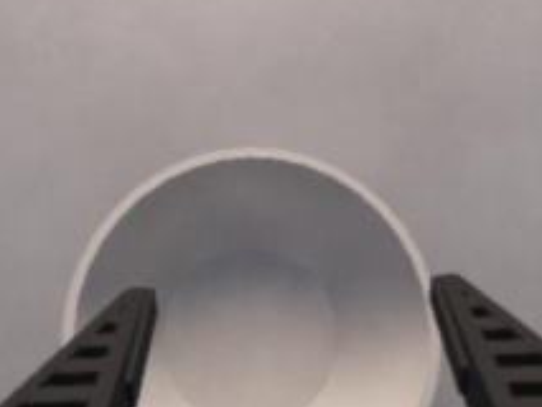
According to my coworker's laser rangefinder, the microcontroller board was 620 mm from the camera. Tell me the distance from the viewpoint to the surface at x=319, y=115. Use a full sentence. The surface at x=319, y=115 is at a depth of 261 mm.
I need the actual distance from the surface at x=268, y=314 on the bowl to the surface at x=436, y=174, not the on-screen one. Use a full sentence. The Euclidean distance from the surface at x=268, y=314 on the bowl to the surface at x=436, y=174 measures 78 mm.
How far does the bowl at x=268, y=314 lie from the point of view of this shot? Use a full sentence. The distance from the camera to the bowl at x=268, y=314 is 236 mm.
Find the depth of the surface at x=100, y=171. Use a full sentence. Seen from the camera, the surface at x=100, y=171 lies at a depth of 250 mm.
